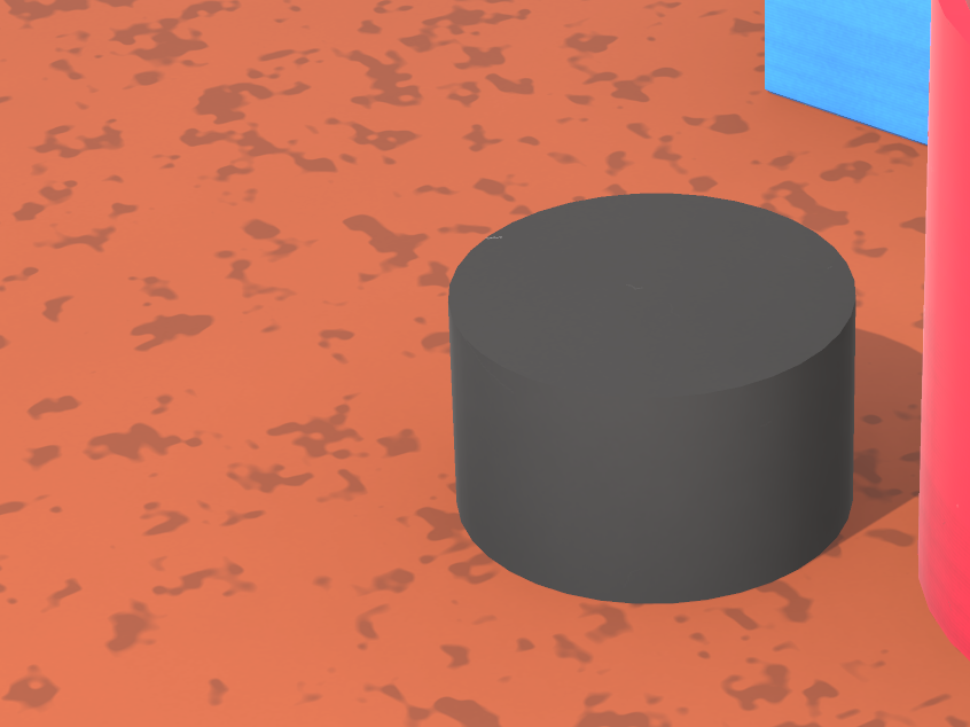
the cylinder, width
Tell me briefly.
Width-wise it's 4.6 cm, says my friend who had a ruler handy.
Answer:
The cylinder has a width of 4.6 cm.
